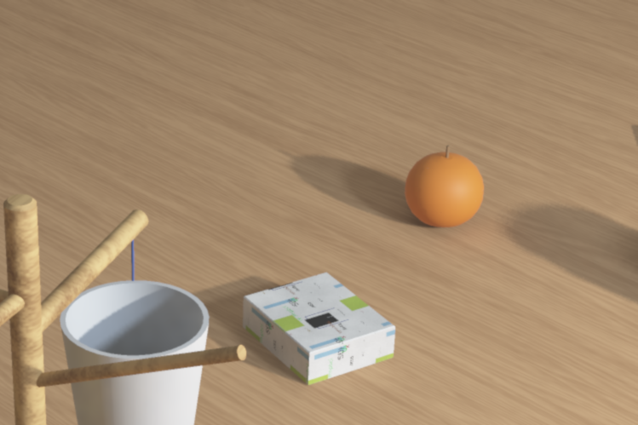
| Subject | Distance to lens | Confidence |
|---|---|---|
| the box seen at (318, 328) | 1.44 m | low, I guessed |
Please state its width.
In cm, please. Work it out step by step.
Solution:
Depth ~ 127.8 cm
Endpoints: (262, 344), (375, 311)
Apparent size = sqrt((375 - 262)**2 + (344 - 311)**2) = 118 px
Focal length ~ 1770 px
True size = depth * apparent size / focal length = 127.8 * 118 / 1770 = 8.5 cm
